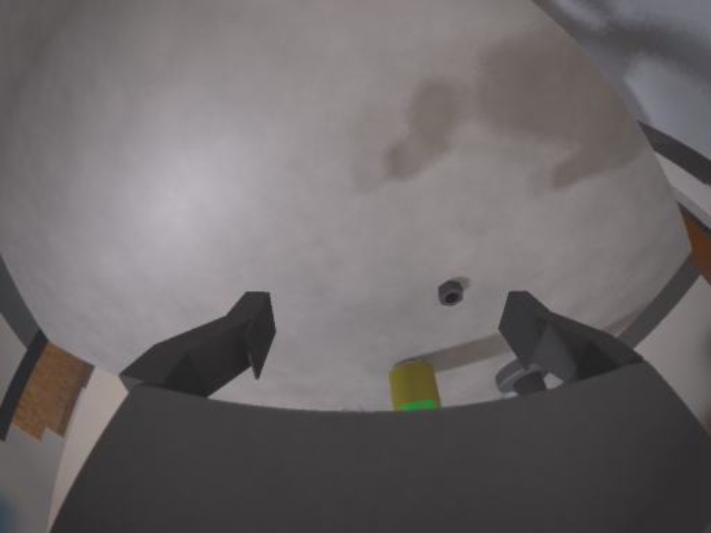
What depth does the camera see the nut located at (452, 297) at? 22.5 centimeters.
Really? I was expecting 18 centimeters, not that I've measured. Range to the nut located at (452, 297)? 22.5 centimeters.
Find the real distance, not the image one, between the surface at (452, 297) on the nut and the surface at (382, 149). 13.7 centimeters.
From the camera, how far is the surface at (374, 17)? 10.1 centimeters.
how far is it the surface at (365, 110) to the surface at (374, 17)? 5.3 centimeters.
